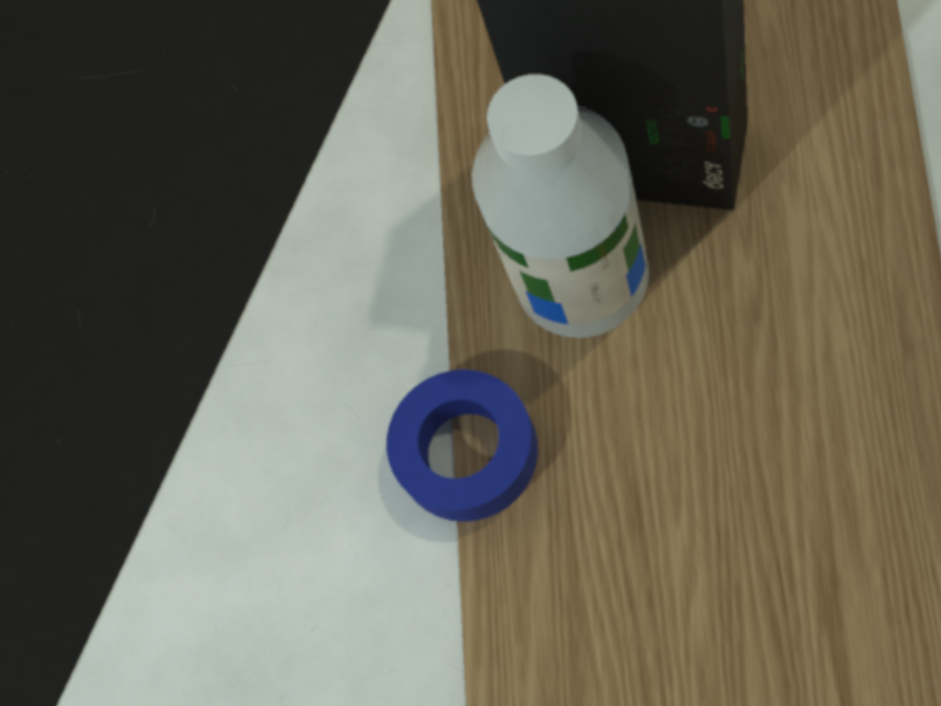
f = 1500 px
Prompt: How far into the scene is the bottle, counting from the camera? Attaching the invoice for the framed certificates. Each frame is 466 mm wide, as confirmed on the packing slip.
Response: 514 mm.

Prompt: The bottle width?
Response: 52 mm.

